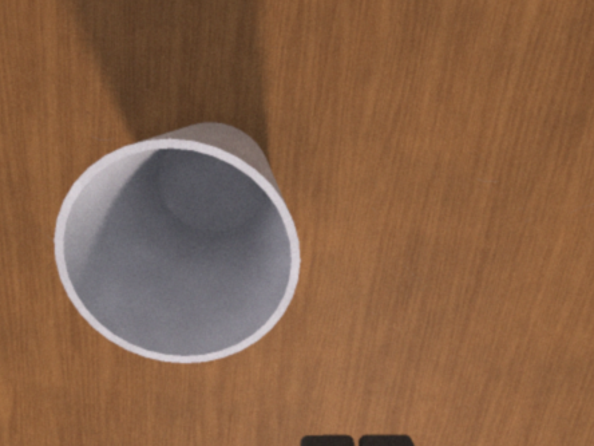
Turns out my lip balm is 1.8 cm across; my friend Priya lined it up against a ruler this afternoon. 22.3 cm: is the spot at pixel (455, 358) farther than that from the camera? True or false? True
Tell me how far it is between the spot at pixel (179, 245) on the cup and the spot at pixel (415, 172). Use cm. Roughly 12.5 cm in a straight line.
